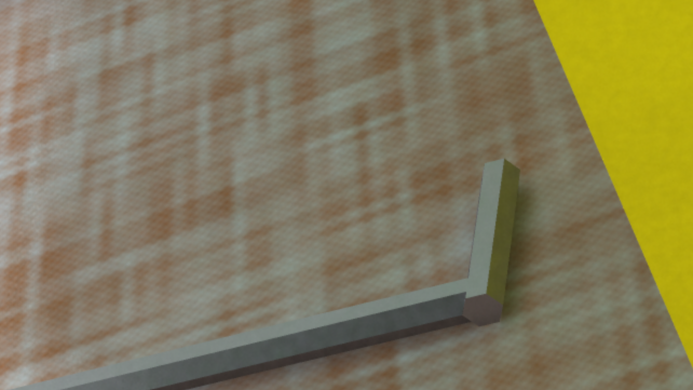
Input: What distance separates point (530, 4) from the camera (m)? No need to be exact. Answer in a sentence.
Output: That's 0.43 metres.
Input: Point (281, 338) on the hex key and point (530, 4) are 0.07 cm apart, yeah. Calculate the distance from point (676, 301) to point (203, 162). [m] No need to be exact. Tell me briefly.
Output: About 0.17 metres, straight-line.
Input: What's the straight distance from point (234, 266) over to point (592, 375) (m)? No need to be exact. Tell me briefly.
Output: Straight line: 0.06 metres.
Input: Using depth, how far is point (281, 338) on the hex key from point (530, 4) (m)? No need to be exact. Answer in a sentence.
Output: I think there's been a mix-up: it looks like 0.07 metres, not 0.07 cm.
